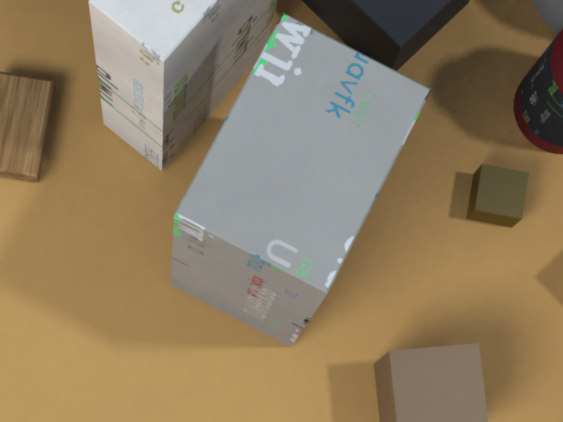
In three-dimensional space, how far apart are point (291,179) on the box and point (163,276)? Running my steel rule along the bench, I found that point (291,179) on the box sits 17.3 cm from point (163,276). 17.3 cm
